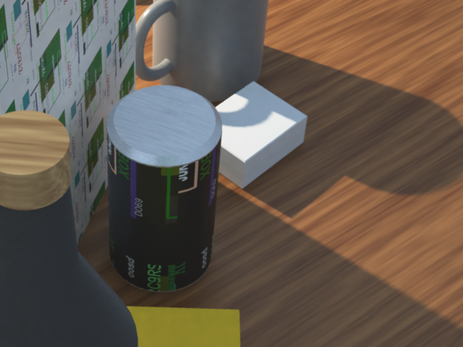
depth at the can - 24.6 inches
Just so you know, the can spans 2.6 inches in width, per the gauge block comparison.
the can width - 2.6 inches
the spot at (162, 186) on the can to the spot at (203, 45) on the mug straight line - 7.7 inches
